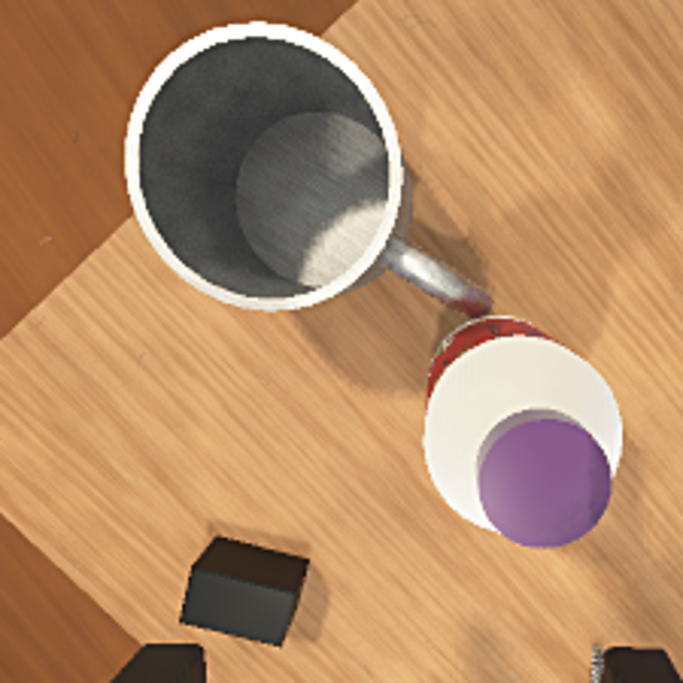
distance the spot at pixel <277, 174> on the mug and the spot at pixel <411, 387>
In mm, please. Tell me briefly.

Approximately 95 millimetres.

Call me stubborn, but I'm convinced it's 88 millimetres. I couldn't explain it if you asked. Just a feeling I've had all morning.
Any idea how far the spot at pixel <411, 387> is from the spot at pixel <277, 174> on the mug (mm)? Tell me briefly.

Around 95 millimetres.

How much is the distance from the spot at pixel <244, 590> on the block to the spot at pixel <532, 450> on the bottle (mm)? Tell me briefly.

Approximately 165 millimetres.

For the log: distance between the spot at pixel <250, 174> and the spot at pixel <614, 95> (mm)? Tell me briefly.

The distance is about 140 millimetres.

